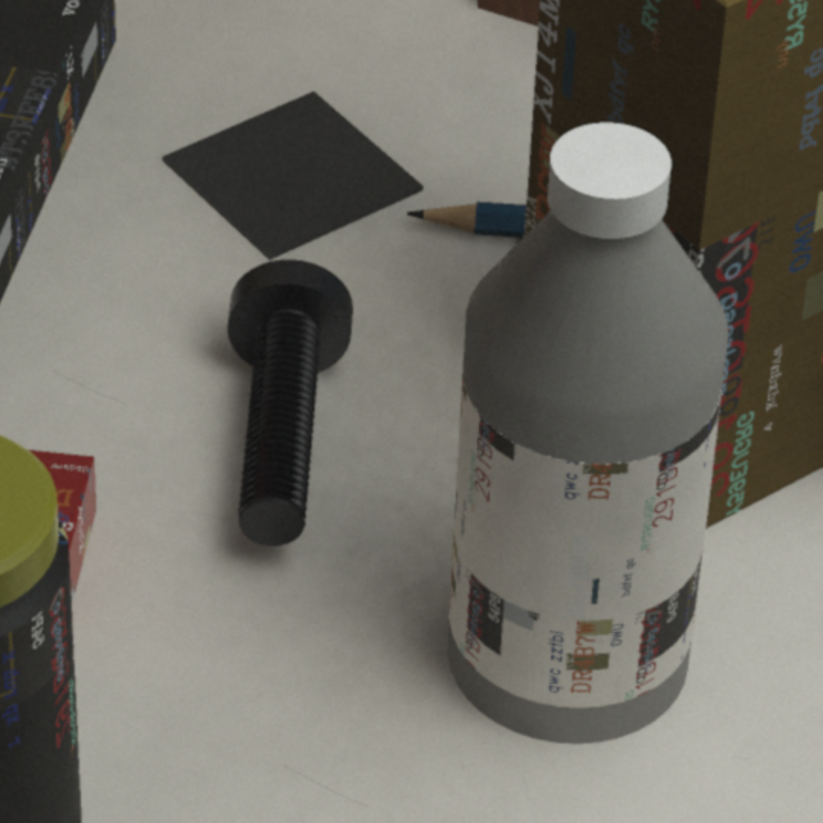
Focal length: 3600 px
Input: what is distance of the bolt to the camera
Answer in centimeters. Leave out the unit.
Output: 107.4
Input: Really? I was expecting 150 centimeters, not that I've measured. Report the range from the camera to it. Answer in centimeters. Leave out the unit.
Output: 107.4
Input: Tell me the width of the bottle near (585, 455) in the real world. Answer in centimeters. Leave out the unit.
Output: 6.7
